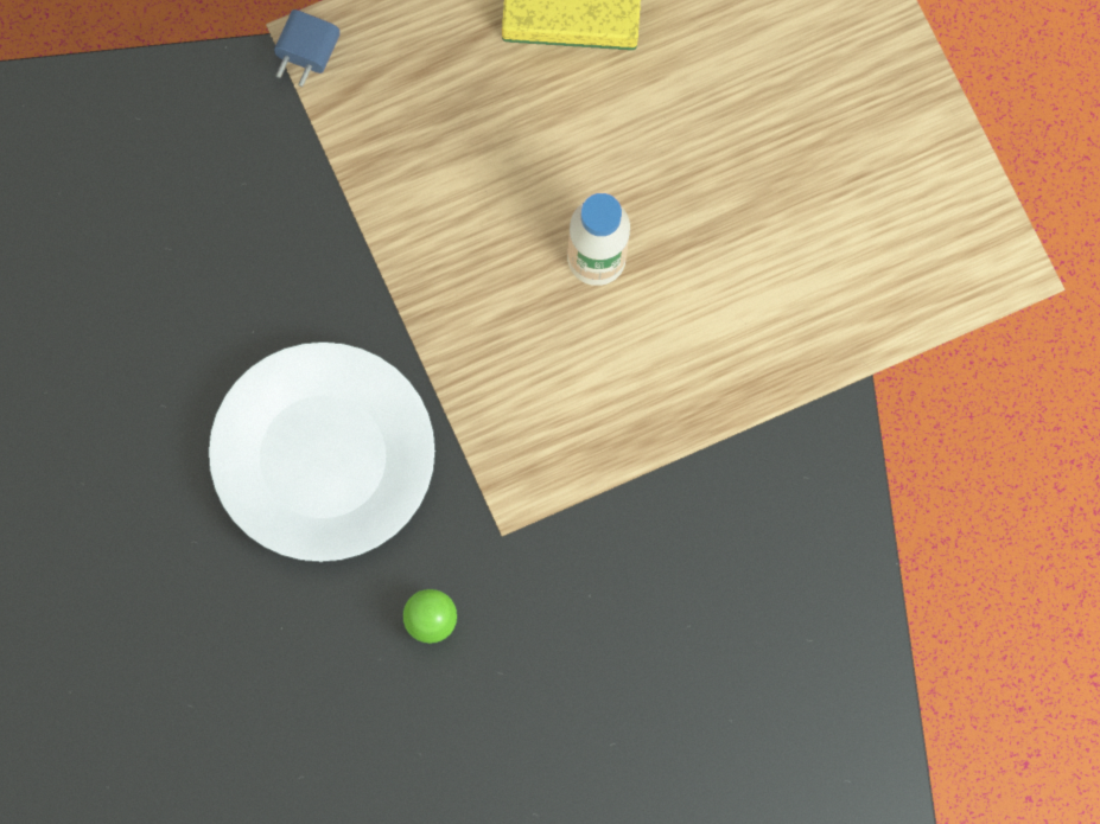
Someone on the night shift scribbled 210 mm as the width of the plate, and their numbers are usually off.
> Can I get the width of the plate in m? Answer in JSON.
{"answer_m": 0.17}
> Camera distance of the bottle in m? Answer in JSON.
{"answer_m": 2.93}
